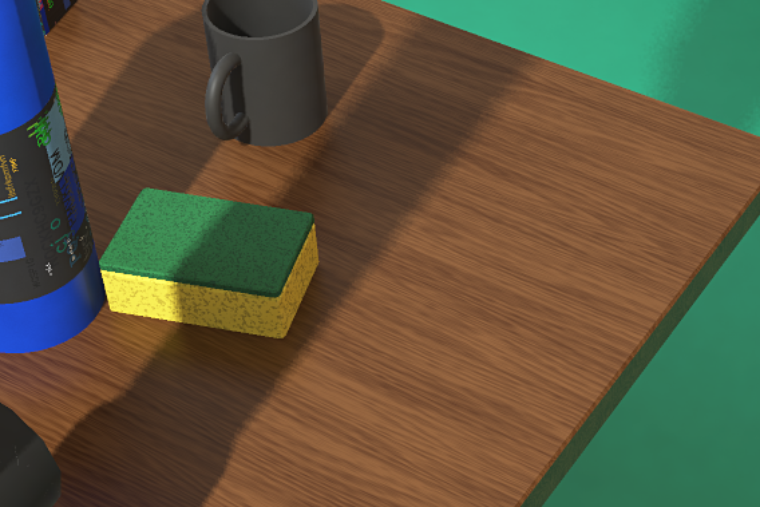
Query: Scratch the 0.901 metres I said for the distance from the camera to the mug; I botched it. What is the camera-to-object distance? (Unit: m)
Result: 1.017 metres
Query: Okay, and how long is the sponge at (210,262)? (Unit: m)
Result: 0.119 metres
